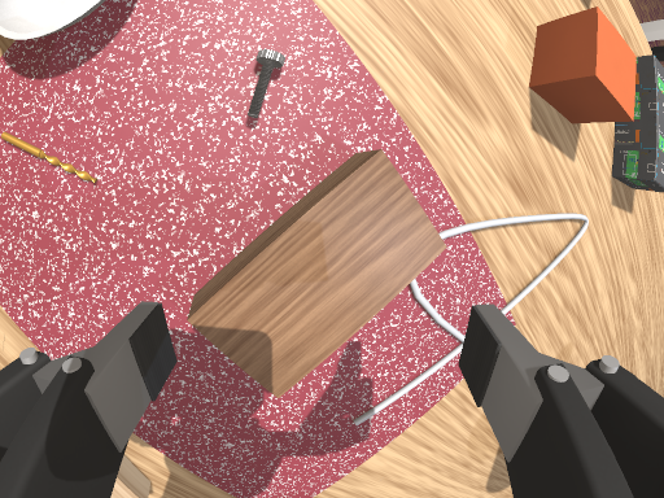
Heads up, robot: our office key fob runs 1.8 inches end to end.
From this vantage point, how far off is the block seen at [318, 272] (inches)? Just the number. 5.1
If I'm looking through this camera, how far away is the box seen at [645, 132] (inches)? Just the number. 7.1
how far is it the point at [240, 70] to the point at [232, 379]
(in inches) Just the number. 5.7
